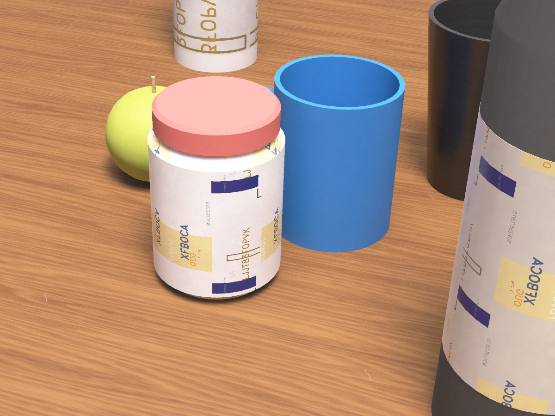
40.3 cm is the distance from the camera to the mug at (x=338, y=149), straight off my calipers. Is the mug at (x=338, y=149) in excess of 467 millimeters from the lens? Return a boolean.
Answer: False
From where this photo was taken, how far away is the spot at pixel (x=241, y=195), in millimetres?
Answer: 368 millimeters
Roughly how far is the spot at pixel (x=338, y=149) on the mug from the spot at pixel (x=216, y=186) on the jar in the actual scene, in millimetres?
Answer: 66 millimeters
